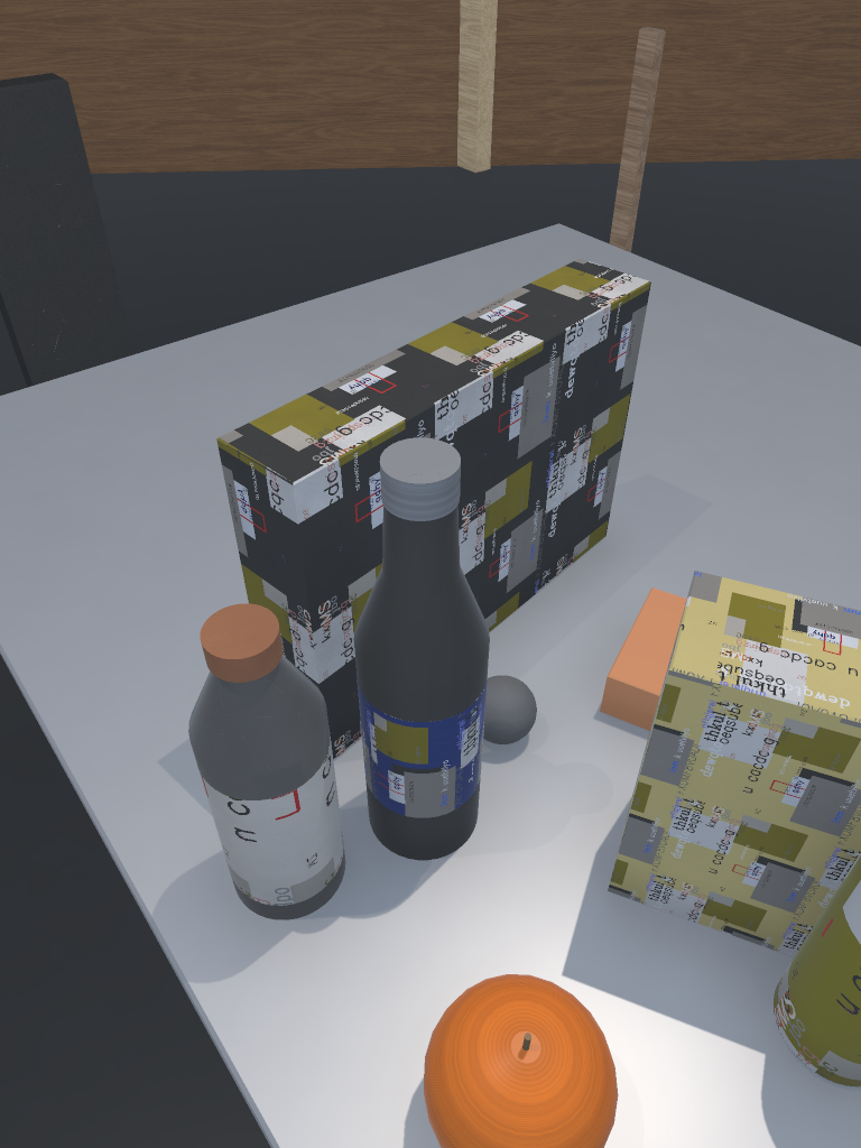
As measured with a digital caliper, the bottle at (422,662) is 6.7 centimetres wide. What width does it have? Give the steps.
Real size = 6.7 cm, as given
So the width is 6.7 cm.
